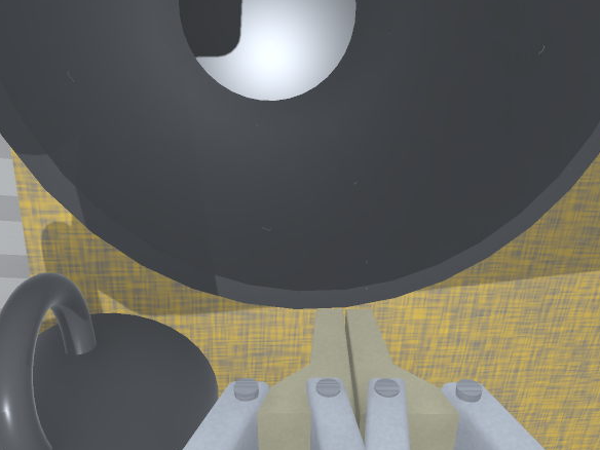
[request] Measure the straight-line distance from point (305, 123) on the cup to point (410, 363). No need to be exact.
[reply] ~0.13 meters
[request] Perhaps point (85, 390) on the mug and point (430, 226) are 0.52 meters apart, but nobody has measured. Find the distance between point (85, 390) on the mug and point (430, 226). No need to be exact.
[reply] ~0.12 meters
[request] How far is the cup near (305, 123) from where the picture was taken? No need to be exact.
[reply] ~0.14 meters
